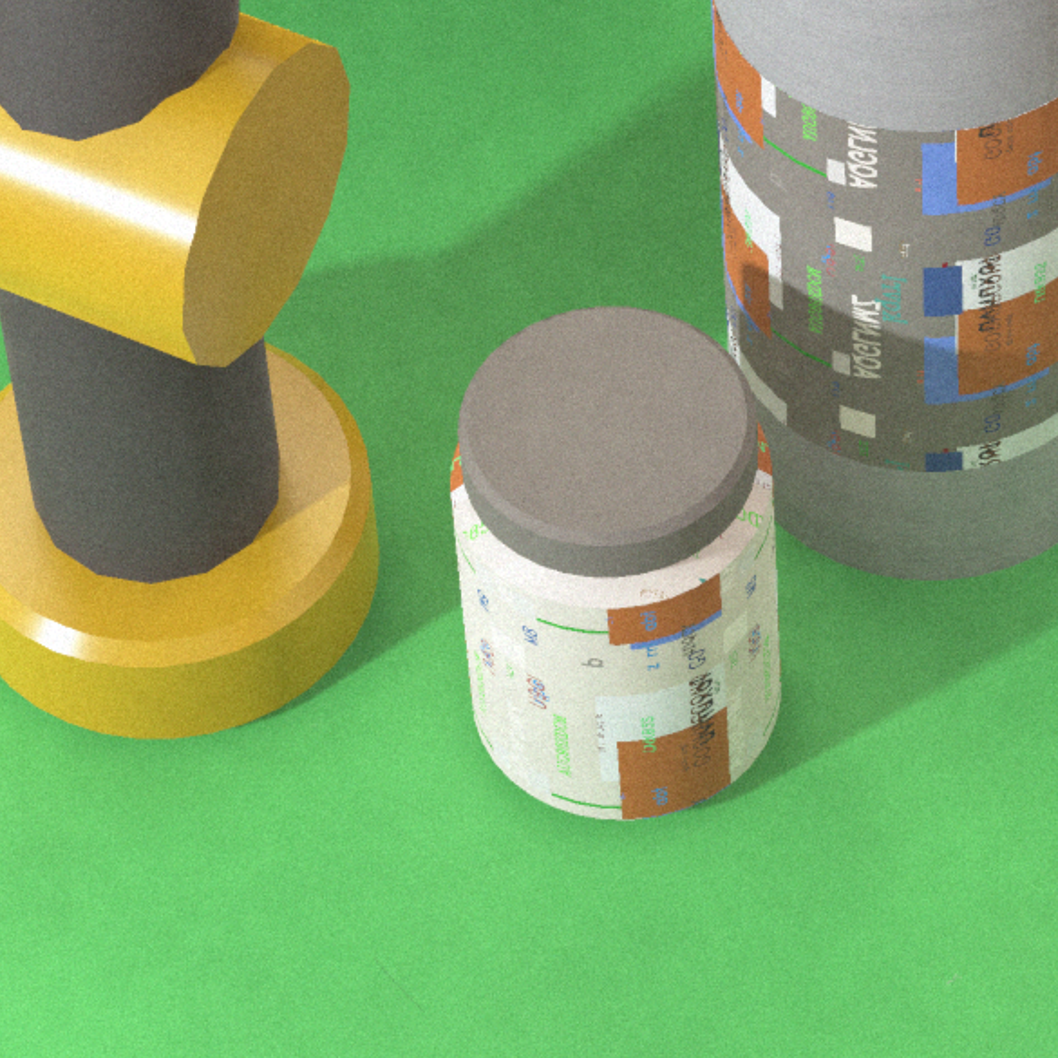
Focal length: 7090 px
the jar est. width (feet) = 0.2
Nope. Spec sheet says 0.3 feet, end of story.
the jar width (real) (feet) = 0.3
